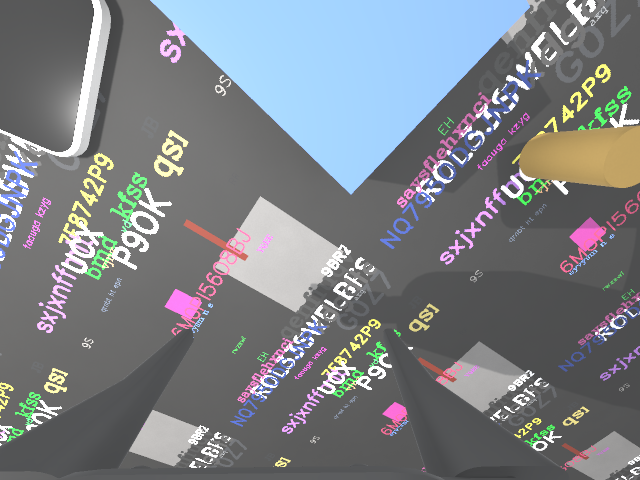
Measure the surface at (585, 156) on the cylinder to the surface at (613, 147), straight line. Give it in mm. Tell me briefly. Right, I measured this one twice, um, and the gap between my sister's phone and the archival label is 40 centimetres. About 9 mm apart.
